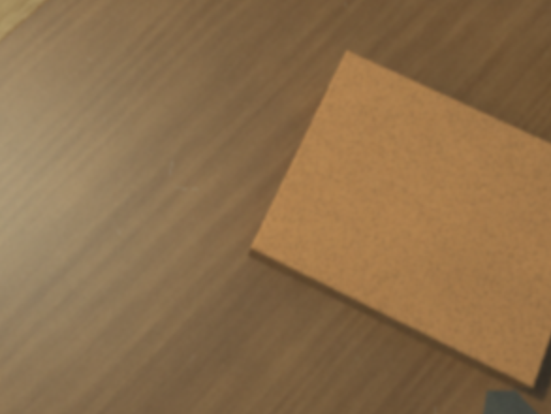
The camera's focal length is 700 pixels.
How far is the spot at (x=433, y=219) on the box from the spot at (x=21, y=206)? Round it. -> approx 20 cm
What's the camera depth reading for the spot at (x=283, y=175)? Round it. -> Maybe 35 cm.
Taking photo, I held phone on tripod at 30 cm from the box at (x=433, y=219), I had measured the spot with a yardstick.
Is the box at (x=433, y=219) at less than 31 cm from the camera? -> yep
